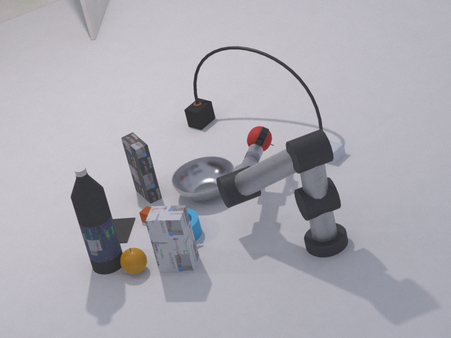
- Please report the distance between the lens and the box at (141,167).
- 4.57m.
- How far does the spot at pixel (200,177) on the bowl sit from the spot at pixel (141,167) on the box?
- 0.19m.
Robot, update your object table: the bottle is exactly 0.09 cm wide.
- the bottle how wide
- 0.09 cm can't be right. It looks like about 0.09m.
